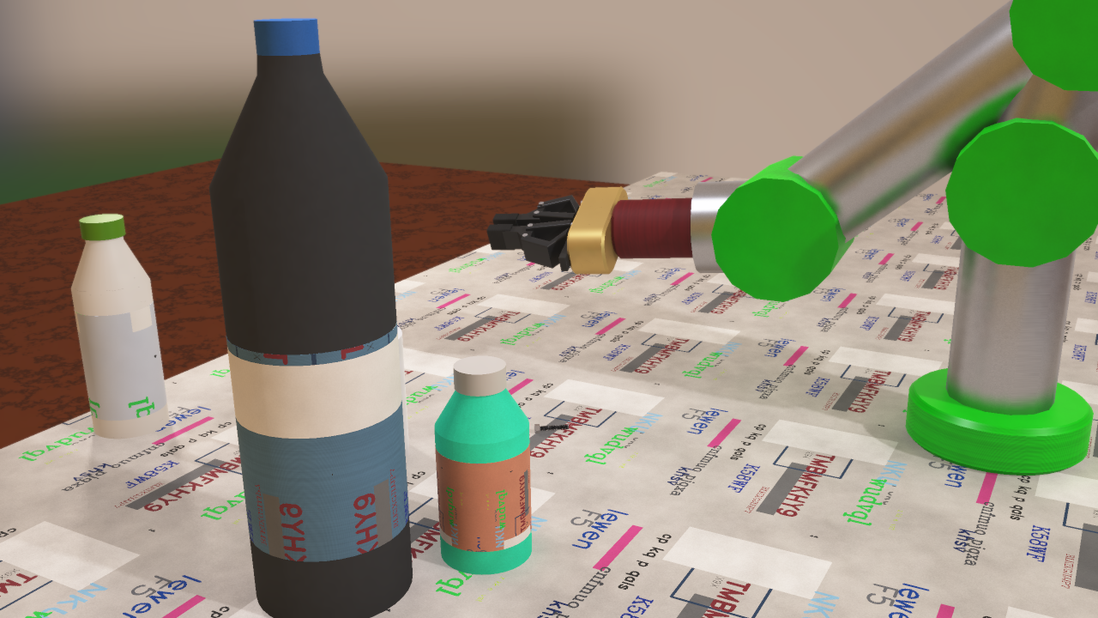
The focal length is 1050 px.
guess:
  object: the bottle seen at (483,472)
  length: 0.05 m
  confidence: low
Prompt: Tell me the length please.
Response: 0.126 m or so.

